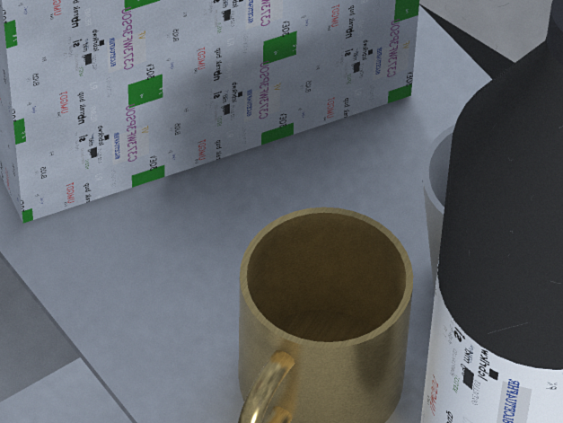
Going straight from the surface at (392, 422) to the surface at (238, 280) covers 0.103 m.
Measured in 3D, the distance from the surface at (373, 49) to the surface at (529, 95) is 0.319 m.
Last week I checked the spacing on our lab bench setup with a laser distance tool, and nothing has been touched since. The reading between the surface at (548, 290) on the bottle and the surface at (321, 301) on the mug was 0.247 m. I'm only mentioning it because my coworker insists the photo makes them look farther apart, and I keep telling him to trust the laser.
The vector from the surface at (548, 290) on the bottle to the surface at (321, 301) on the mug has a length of 0.247 m.
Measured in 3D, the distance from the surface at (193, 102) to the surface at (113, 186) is 0.059 m.
